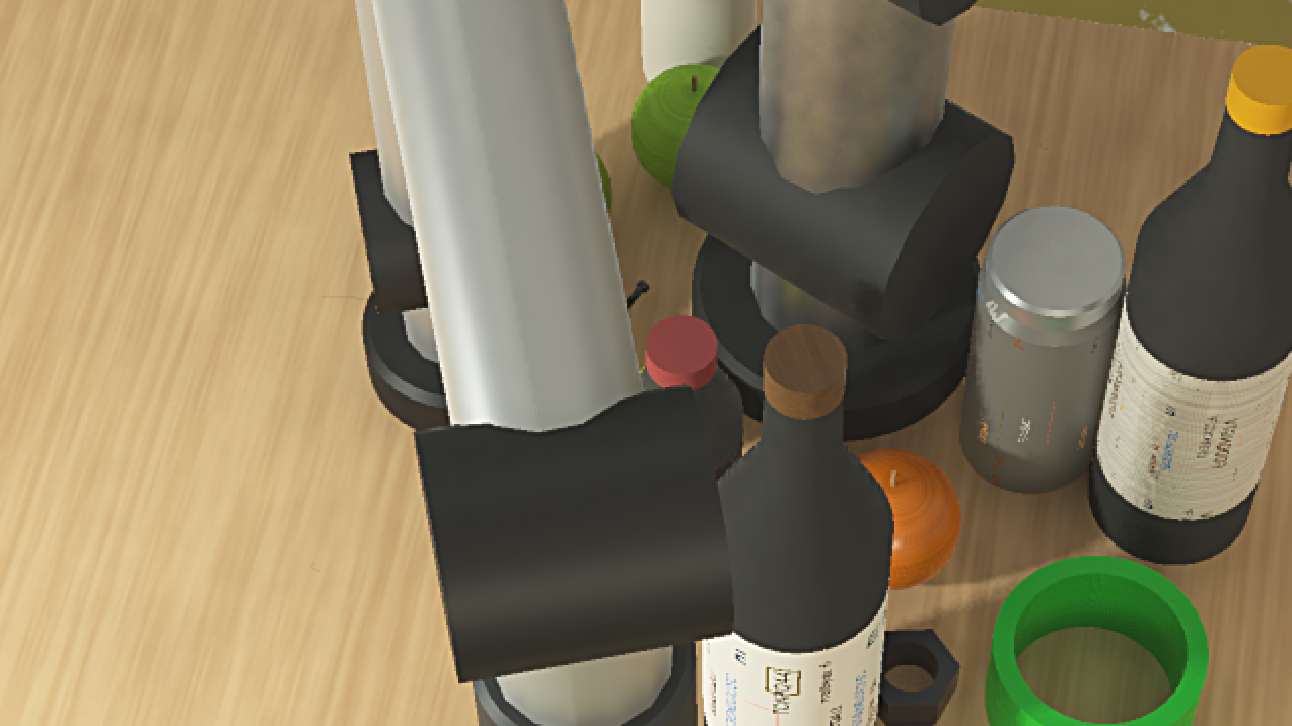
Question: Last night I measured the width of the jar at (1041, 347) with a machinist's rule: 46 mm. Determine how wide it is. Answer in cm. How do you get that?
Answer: Real span ≈ 4.6 cm (given)
No estimate is needed, so the answer is 4.6 cm.
